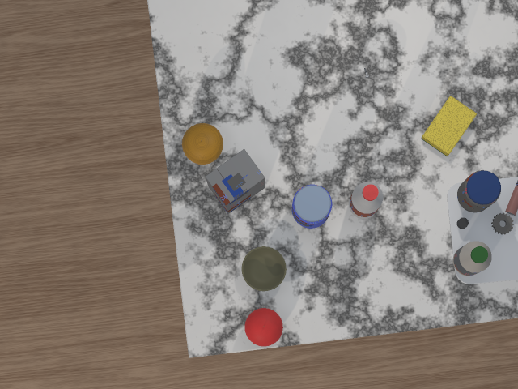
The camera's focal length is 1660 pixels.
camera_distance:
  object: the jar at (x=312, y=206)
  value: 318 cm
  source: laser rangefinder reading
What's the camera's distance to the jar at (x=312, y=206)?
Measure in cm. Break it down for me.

Depth ≈ 318.0 cm (given)
Answer: 318.0 cm
